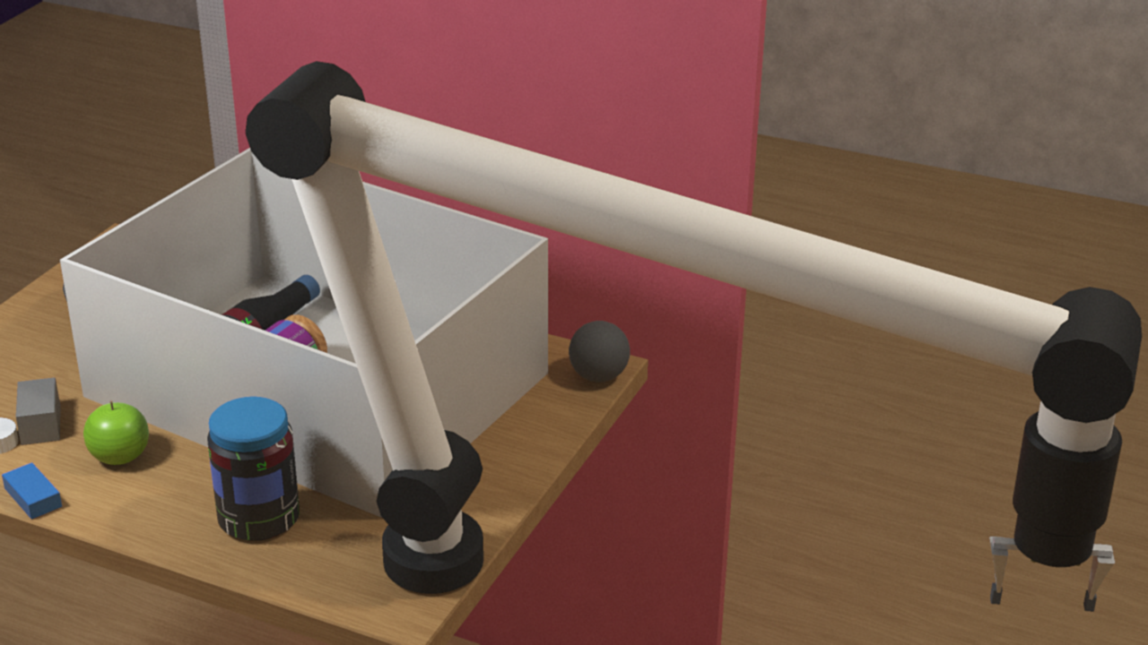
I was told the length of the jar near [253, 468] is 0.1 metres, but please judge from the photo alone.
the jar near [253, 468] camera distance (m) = 1.64
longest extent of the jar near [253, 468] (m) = 0.14
